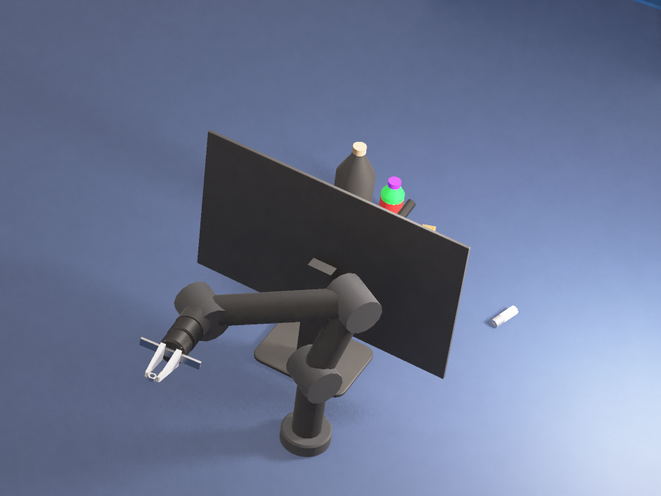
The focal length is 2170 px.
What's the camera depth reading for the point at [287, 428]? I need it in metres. Around 4.45 m.
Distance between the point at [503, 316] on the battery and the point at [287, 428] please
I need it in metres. ~0.61 m
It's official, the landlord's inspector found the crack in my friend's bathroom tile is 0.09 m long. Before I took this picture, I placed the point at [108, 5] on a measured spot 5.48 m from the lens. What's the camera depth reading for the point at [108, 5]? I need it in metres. You said it's 5.48 m.
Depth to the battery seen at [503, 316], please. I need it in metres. The camera is 4.78 m from the battery seen at [503, 316].
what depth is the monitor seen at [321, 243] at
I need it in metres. Depth: 4.44 m.
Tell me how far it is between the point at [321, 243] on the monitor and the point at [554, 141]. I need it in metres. 1.03 m
